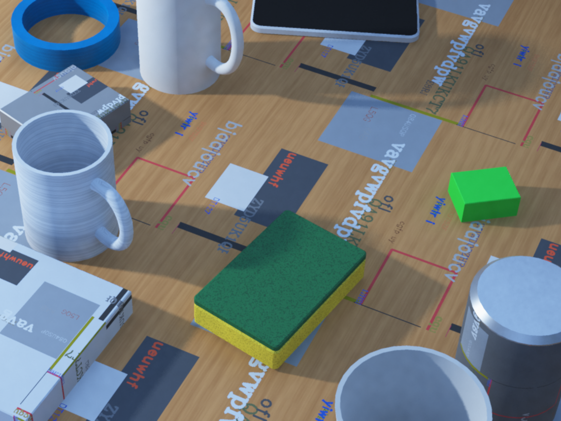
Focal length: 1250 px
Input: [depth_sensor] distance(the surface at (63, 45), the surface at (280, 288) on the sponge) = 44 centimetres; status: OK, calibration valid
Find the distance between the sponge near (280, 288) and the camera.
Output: approximately 116.7 centimetres
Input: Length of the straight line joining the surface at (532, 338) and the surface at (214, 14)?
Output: approximately 55.9 centimetres
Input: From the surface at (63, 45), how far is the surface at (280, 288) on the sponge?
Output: 44 centimetres
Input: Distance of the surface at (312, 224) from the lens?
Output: approximately 122.9 centimetres
